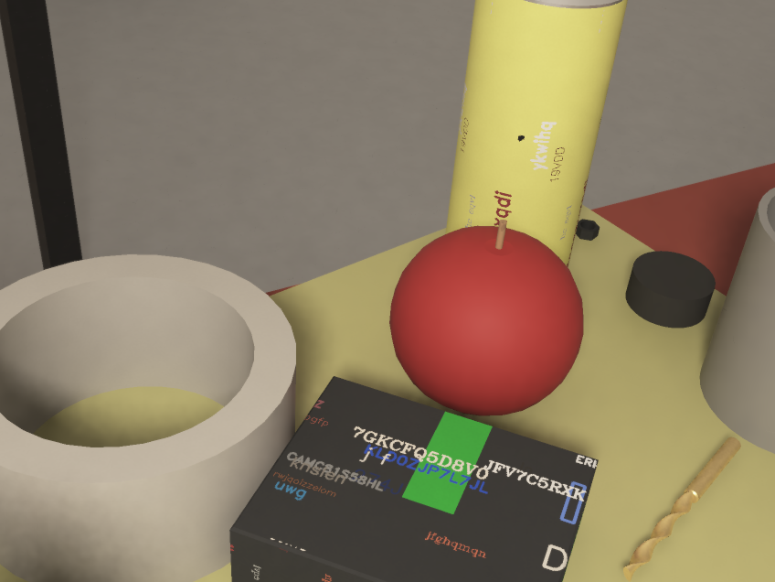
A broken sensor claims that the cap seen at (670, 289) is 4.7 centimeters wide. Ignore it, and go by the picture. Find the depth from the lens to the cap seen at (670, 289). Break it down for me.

Physical size ≈ 3.3 cm
Edges: (630, 278), (709, 300)
Size in the image = √((709 − 630)² + (300 − 278)²) = 82 px
Focal length ≈ 990 px
Depth = focal length × physical size / size in the image = 990 × 3.3 / 82 = 39.8 cm
